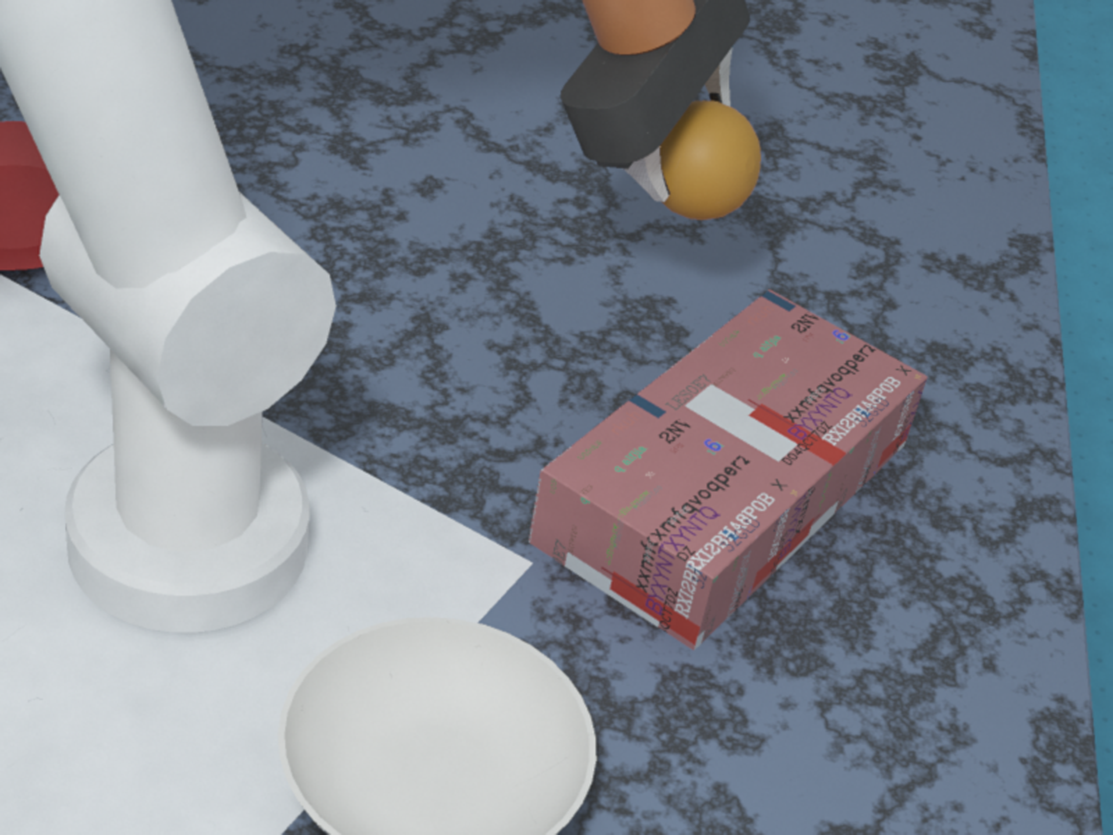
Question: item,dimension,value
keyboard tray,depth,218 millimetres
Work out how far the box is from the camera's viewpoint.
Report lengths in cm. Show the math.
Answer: Physical span ≈ 12.0 cm
Opposite edges: (652, 382), (806, 540)
Span in pixels = √((806 − 652)² + (540 − 382)²) = 221 px
Focal length ≈ 1850 px
Distance = focal length × physical span ÷ span in pixels = 1850 × 12.0 ÷ 221 = 100.5 cm
